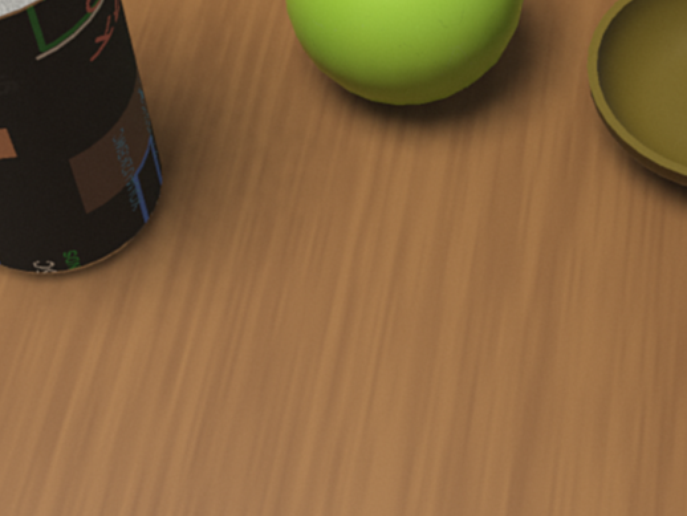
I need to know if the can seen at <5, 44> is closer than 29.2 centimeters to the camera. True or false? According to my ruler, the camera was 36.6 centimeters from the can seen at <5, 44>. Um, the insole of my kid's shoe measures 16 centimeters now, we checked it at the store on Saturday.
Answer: false
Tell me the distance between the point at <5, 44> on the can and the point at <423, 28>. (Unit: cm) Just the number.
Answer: 12.9
